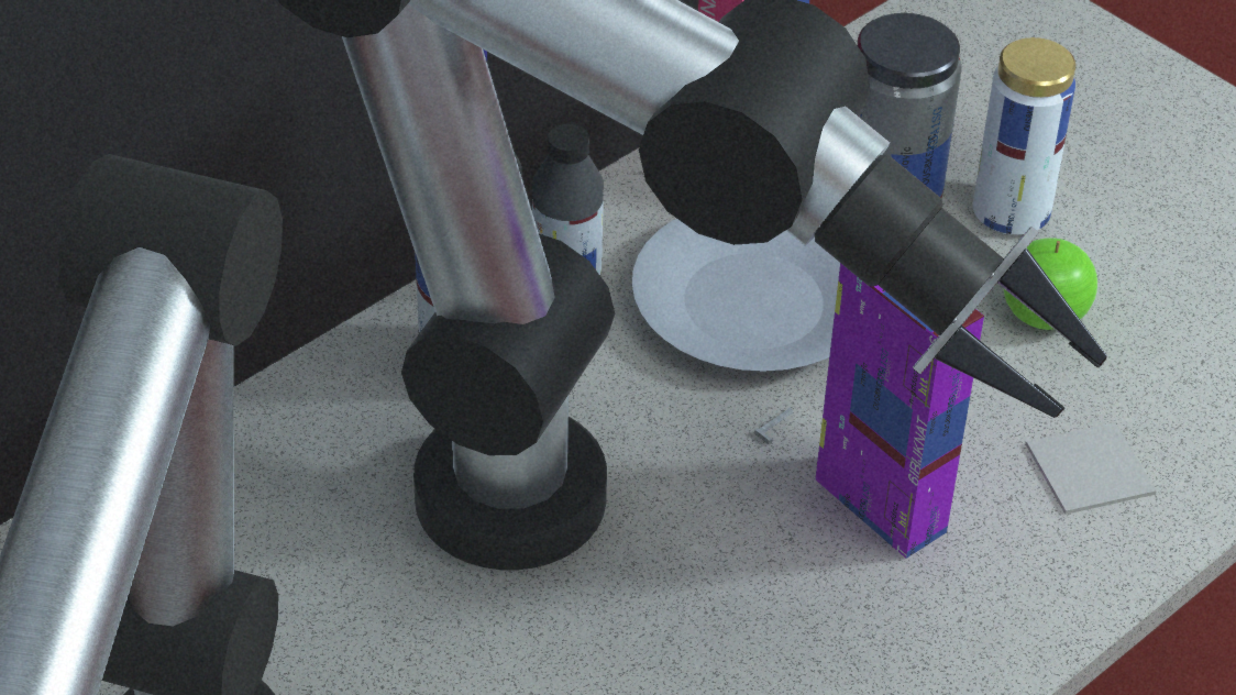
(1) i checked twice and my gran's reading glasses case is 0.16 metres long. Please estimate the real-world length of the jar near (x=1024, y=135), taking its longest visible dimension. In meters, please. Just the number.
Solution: 0.16
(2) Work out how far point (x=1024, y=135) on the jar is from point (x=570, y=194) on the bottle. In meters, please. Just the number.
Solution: 0.35
